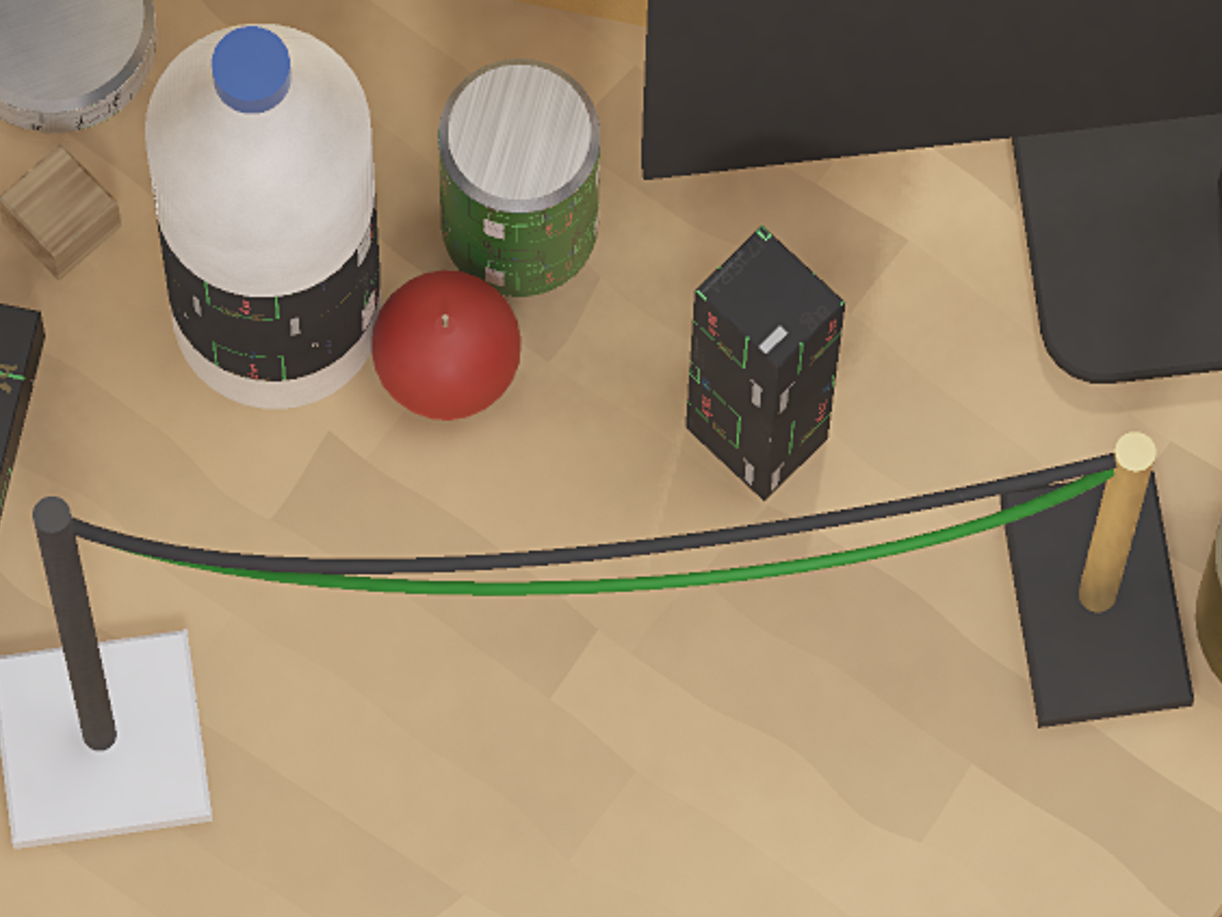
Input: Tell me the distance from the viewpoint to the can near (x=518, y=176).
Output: About 10.1 feet.
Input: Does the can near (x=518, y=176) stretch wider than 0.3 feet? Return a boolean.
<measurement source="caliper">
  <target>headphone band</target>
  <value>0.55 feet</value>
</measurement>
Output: False.
